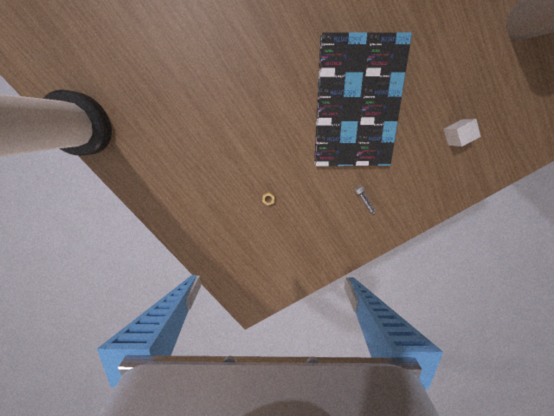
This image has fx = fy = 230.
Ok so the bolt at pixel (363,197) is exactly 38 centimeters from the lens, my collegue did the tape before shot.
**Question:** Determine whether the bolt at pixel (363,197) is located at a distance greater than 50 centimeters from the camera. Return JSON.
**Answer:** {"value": false}

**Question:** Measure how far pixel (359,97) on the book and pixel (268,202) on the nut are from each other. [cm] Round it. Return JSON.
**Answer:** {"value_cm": 21}

